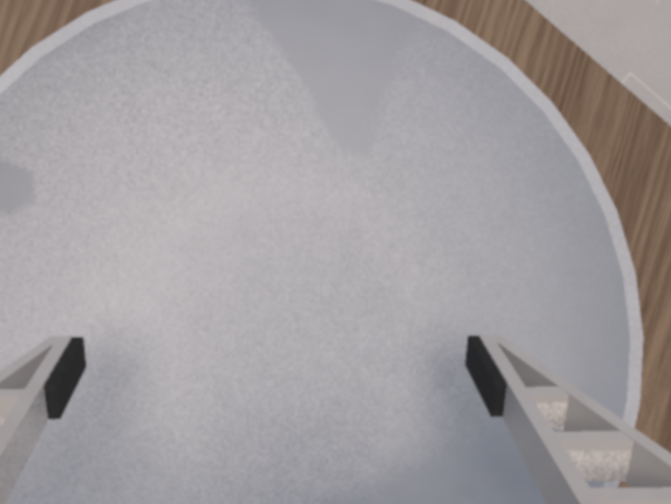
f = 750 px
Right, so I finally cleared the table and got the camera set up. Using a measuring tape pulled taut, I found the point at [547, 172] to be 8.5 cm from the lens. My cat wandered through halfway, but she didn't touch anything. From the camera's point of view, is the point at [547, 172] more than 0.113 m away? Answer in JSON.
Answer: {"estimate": false}
